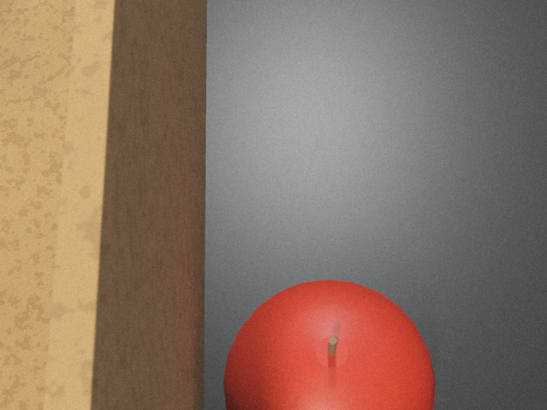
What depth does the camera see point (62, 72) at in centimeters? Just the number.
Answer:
46
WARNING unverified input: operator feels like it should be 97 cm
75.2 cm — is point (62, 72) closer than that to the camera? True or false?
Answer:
true
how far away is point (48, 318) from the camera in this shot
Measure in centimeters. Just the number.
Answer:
40.7
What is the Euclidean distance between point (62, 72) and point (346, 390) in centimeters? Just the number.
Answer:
21.1
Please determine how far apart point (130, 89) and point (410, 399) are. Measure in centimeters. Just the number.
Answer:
16
